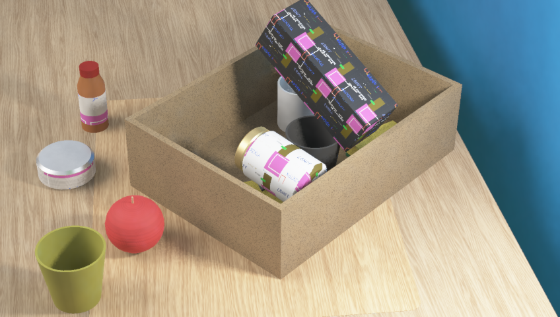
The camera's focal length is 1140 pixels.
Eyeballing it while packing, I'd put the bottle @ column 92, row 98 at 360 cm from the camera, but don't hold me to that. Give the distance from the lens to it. Roughly 175 cm from the viewpoint.
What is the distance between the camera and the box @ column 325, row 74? Estimated at 158 cm.
